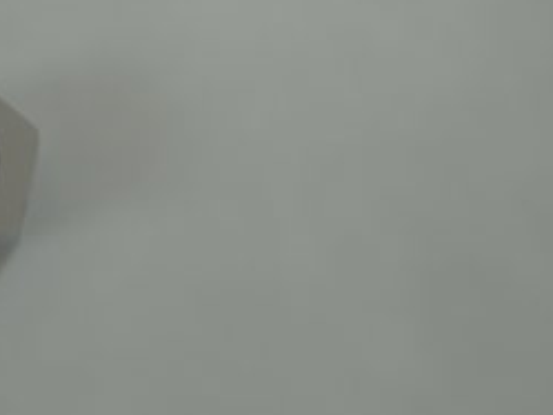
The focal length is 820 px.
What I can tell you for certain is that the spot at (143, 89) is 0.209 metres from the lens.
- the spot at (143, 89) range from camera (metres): 0.209
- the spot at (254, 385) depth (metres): 0.2
